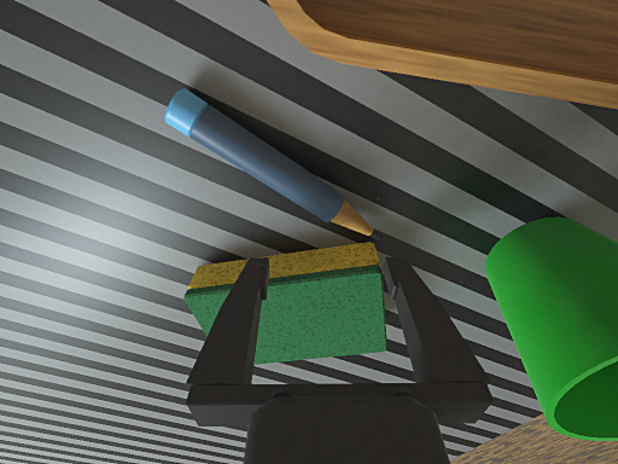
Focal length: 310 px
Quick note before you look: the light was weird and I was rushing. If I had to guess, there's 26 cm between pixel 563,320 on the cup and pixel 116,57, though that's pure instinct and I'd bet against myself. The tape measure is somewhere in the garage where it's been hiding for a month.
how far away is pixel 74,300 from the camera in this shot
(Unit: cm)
19.9
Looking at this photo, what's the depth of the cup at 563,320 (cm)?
11.7
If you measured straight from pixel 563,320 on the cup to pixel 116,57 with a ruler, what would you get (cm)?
20
